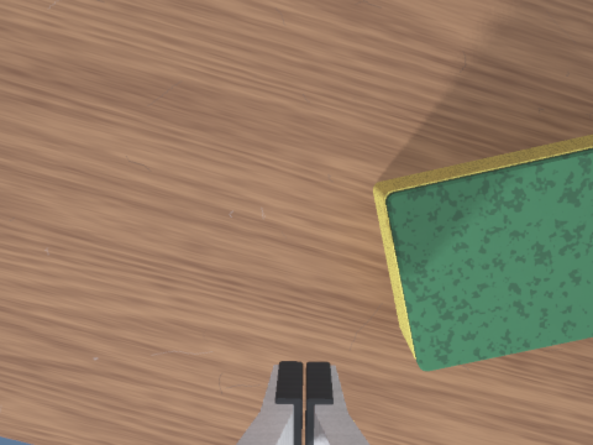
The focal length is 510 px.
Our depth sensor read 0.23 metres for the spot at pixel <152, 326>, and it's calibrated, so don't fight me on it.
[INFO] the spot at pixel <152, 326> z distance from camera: 0.23 metres.
